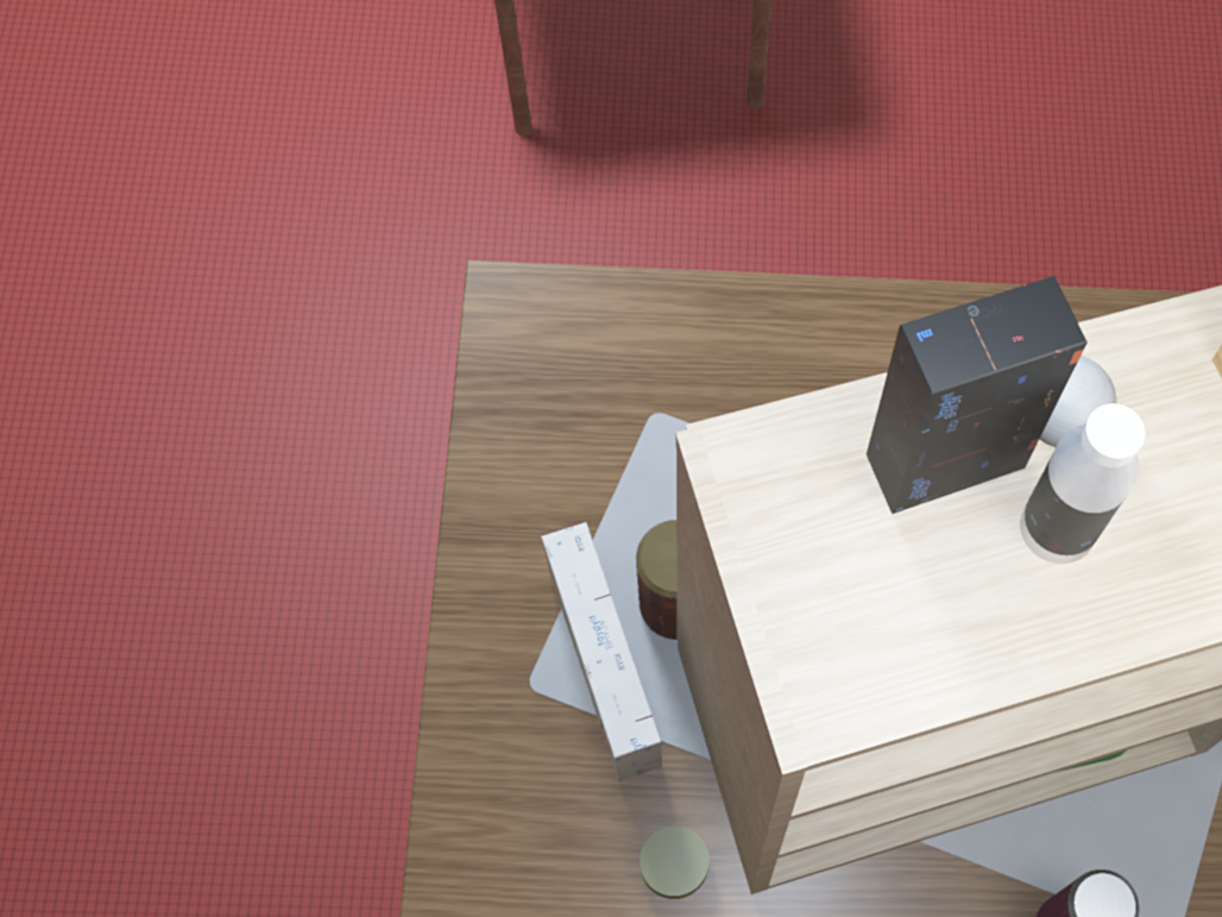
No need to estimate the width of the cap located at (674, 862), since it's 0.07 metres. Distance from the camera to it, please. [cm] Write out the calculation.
Physical size ≈ 7.0 cm (from the question)
Endpoints: (640, 862), (709, 862)
Size in pixels = 709 - 640 = 69 px
Focal length ≈ 1670 px
Distance from the camera = focal length · physical size / size in pixels = 1670 · 7.0 / 69 = 169.4 cm
